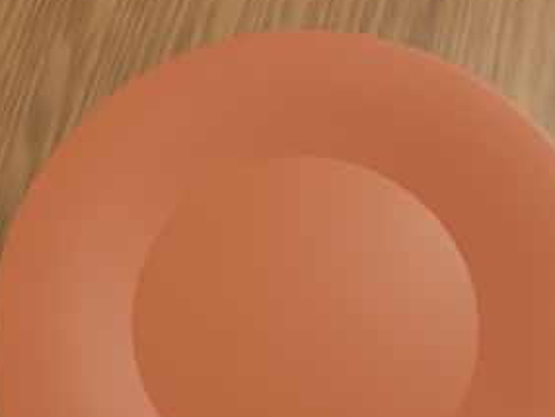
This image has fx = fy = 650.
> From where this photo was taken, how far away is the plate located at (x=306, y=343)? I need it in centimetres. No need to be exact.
26 cm
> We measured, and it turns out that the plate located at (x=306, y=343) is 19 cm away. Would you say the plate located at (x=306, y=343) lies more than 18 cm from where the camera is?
yes
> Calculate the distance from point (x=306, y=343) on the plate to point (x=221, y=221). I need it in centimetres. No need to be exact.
5 cm
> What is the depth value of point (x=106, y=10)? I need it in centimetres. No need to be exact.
23 cm
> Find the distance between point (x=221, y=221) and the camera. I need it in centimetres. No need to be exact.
20 cm
